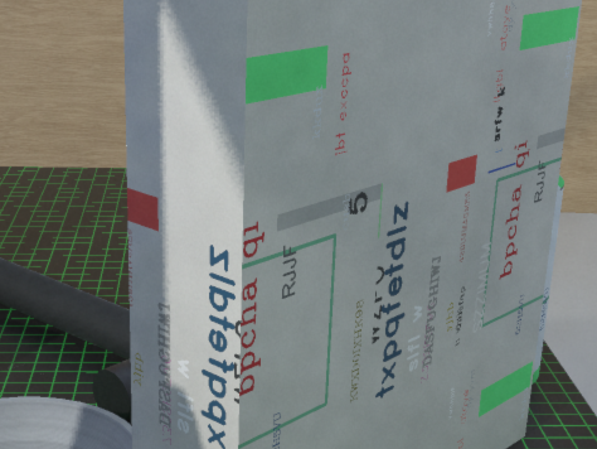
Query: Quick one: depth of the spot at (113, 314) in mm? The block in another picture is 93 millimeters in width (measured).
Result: 596
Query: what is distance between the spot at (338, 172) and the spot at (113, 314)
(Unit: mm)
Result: 256
